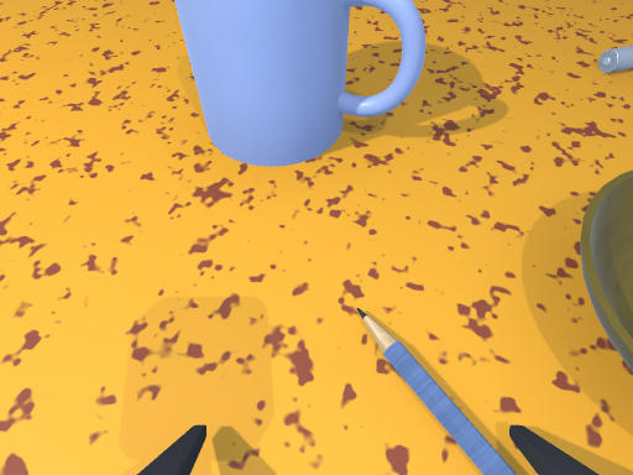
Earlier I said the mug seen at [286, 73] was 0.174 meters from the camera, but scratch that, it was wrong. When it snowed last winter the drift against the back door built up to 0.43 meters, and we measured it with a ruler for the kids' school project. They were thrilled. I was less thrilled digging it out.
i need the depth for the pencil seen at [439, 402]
0.127 meters
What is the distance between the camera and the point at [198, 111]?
0.238 meters
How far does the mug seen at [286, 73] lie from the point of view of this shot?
0.169 meters
